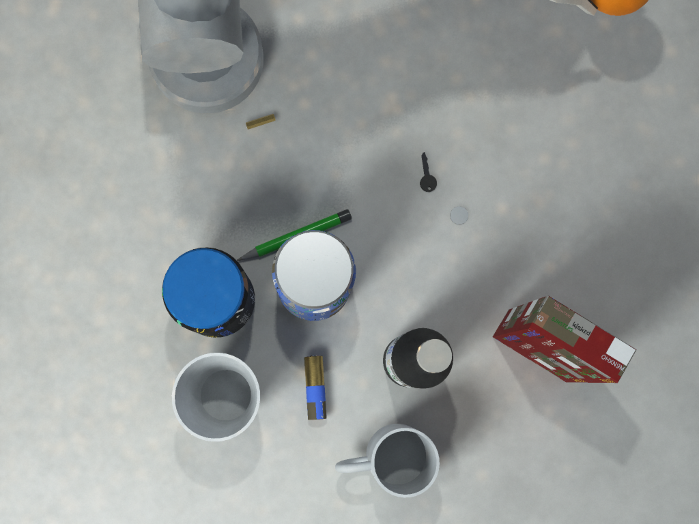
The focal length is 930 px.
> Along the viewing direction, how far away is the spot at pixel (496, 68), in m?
It's about 1.11 meters away.
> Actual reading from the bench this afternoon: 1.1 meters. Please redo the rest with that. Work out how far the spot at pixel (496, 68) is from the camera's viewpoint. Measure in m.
The depth is 1.1 meters.
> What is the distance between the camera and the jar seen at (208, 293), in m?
The depth is 0.919 meters.
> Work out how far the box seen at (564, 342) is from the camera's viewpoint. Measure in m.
That's 0.878 meters.
